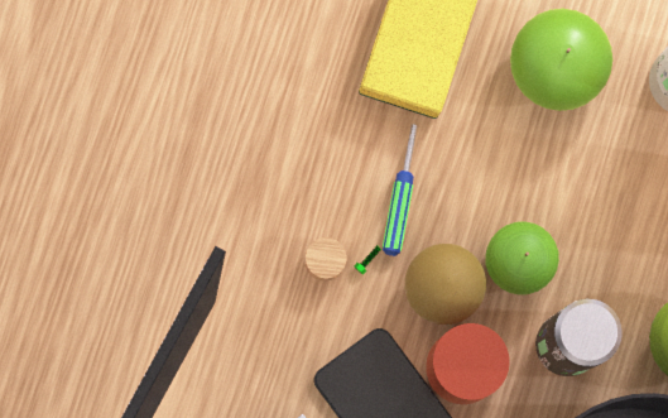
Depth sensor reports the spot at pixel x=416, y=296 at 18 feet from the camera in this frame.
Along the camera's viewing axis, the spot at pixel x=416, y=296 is 18 feet out.
